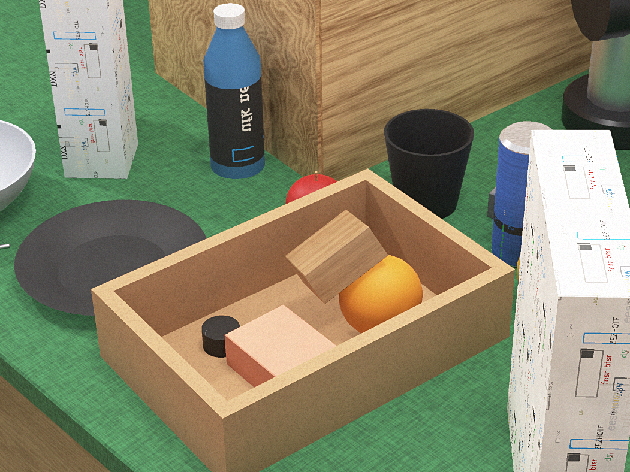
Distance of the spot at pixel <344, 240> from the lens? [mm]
1184

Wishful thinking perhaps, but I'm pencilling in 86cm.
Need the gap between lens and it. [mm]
1184

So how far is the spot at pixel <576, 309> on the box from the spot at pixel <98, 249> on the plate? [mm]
615

